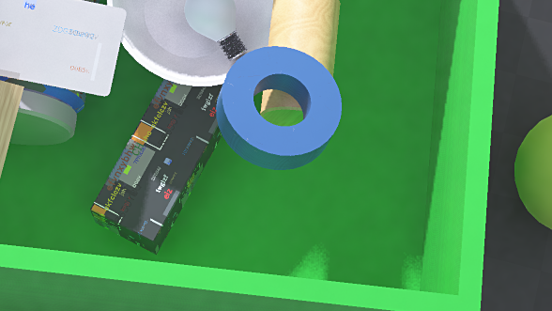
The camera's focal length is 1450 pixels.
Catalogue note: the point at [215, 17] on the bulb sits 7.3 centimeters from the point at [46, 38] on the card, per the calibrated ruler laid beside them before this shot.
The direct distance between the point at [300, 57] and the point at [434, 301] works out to 11.6 centimeters.
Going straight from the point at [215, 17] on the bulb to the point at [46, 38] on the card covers 7.3 centimeters.
